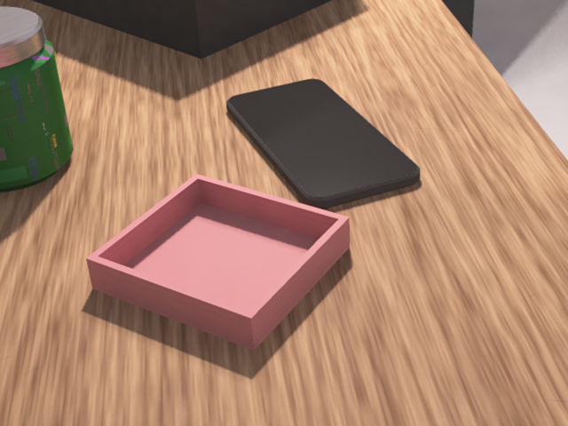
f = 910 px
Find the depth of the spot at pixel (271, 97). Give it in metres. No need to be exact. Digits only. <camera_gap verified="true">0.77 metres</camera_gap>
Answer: 0.77
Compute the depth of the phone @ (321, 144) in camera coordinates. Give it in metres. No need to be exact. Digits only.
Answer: 0.7
